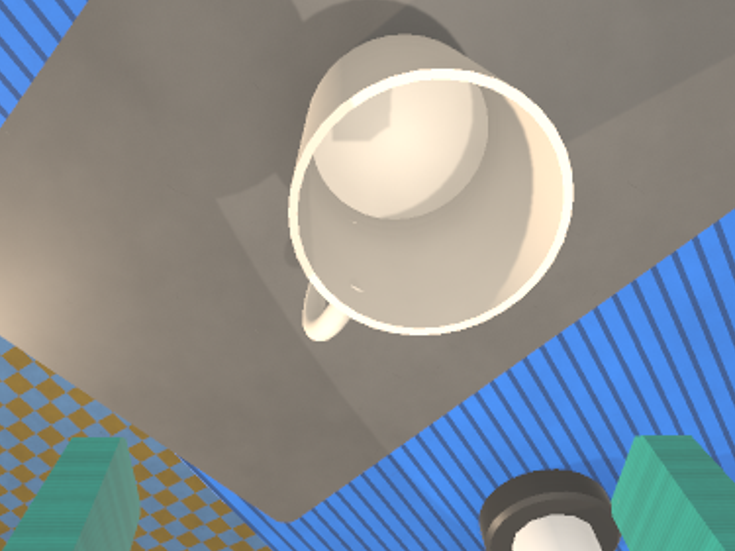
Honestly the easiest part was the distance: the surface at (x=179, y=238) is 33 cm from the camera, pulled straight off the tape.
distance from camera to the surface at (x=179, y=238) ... 33 cm
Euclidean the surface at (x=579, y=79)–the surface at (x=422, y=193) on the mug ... 9.4 cm
